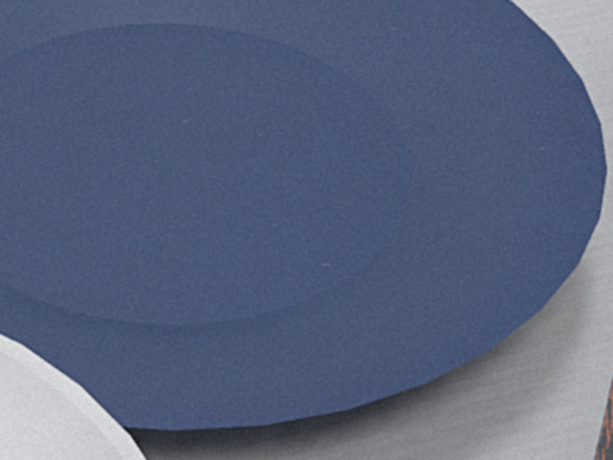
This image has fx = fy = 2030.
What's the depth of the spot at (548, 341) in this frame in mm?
395
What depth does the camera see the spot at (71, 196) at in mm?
413
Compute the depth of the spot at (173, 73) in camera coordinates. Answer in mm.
449
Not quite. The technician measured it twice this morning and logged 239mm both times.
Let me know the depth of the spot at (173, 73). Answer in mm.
239
